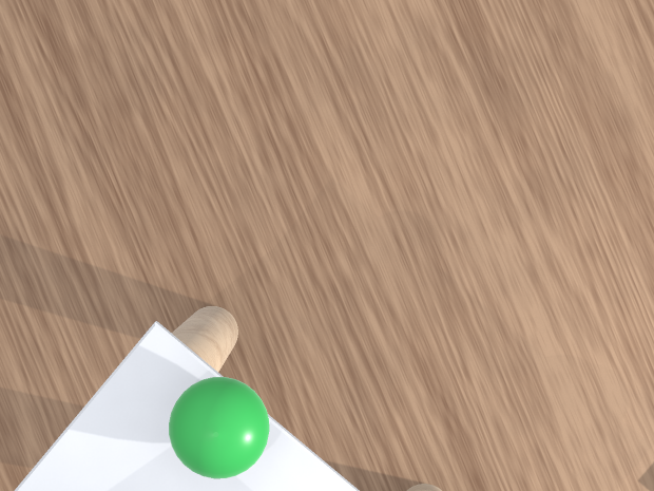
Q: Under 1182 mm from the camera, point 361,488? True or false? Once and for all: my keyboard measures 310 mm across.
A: True
